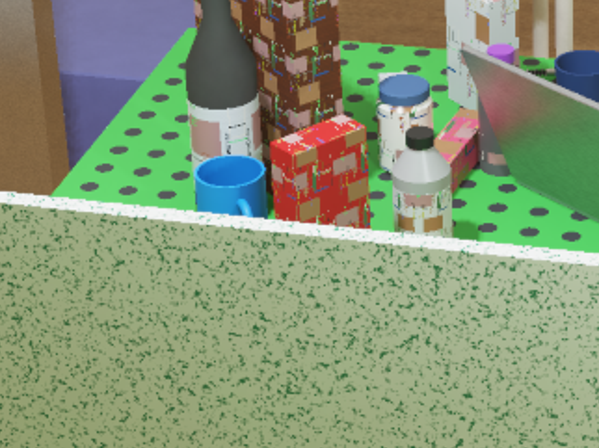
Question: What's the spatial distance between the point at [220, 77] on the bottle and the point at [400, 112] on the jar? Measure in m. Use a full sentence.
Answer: The straight-line distance between the point at [220, 77] on the bottle and the point at [400, 112] on the jar is 0.24 m.

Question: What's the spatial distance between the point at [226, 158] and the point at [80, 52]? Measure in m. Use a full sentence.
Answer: Measured in 3D, the distance from the point at [226, 158] to the point at [80, 52] is 1.49 m.

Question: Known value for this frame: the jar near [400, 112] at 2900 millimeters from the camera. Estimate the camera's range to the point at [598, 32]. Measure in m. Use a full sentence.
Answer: The point at [598, 32] has a depth from the camera of 4.86 m.

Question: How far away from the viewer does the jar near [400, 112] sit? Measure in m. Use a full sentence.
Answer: Seen from the camera, the jar near [400, 112] lies at a depth of 2.9 m.

